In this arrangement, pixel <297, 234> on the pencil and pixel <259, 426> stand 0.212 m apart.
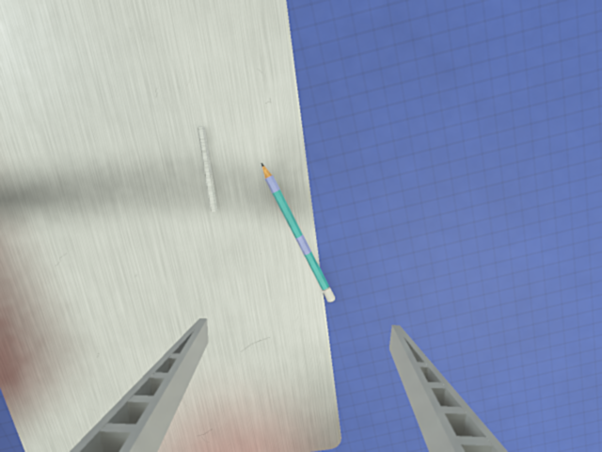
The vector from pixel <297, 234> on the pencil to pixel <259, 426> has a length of 0.212 m.
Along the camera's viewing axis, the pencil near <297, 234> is 0.282 m out.
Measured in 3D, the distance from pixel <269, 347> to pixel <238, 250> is 0.104 m.
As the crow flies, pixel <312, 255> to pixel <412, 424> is 0.218 m.
